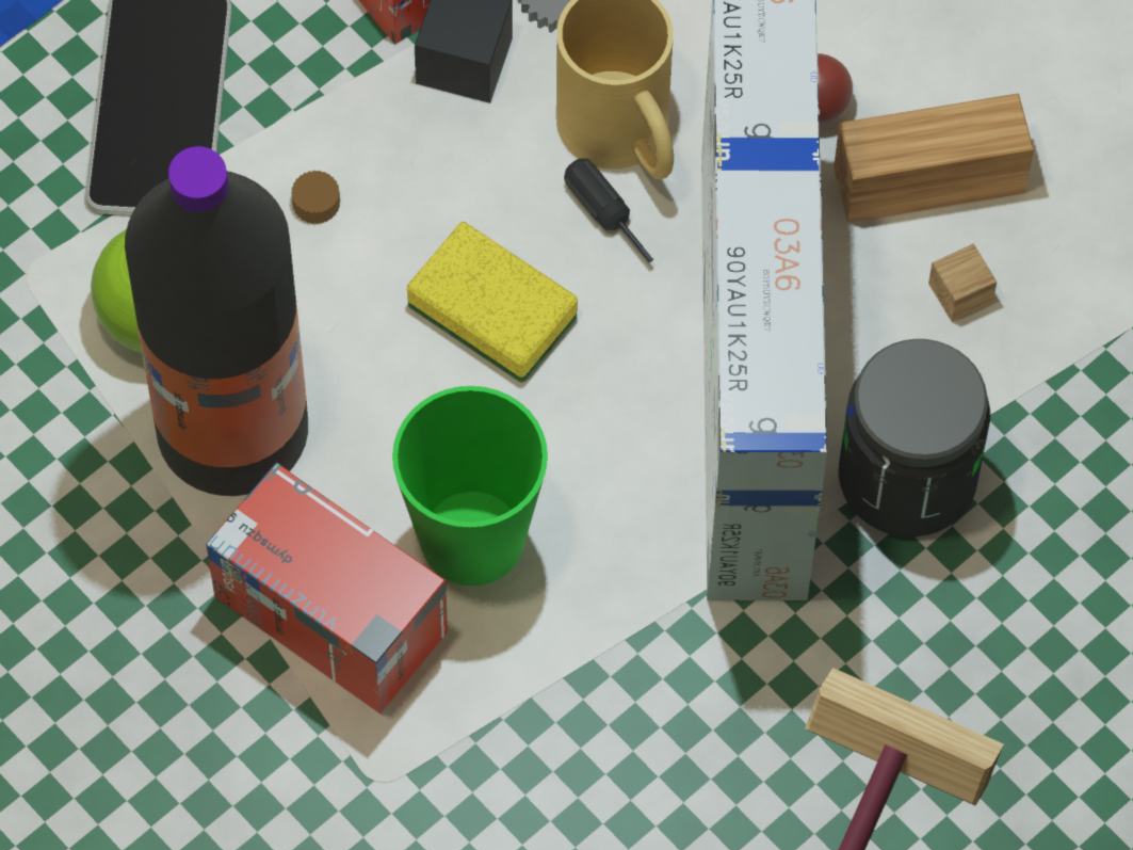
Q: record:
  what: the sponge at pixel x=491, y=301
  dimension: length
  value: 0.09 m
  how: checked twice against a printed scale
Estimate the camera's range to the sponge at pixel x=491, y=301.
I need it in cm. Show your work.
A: True size ~ 9.0 cm (given)
Opposite edges: (429, 259), (555, 343)
Size in the image = sqrt((555 - 429)**2 + (343 - 259)**2) = 151 px
Focal length ~ 4720 px
Depth = focal length * true size / size in the image = 4720 * 9.0 / 151 = 281.3 cm
